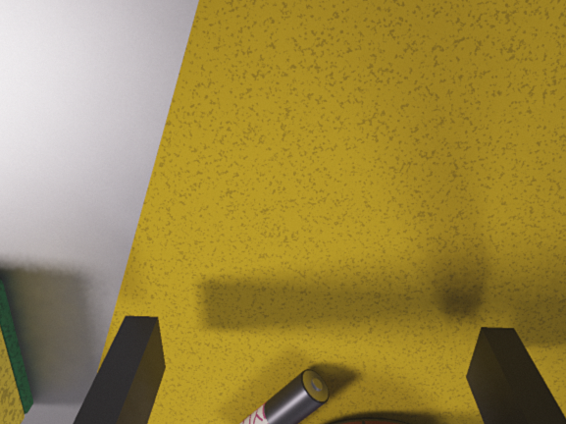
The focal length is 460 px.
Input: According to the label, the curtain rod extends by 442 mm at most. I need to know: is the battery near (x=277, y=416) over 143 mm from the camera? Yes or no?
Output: Yes
